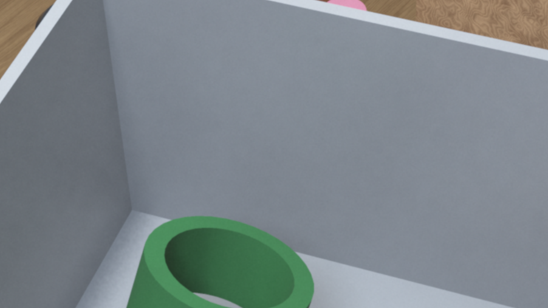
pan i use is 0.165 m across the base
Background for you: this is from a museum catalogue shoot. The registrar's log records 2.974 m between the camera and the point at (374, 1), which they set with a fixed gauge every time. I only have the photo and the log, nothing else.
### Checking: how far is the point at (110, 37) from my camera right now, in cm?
120

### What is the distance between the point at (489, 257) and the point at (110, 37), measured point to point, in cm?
33.1

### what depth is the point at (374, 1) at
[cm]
297.4

